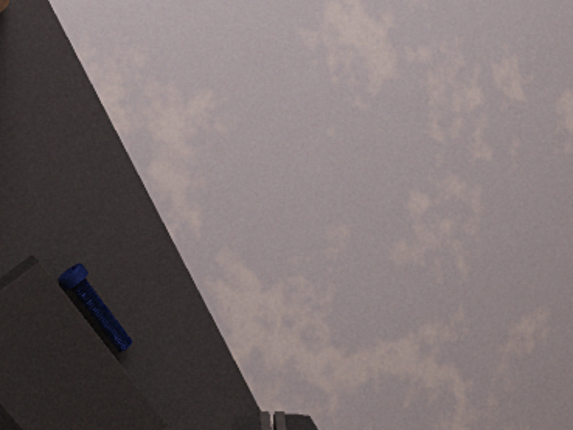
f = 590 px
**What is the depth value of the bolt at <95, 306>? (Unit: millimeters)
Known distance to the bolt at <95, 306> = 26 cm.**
In camera coordinates, the bolt at <95, 306> has a depth of 260 millimetres.

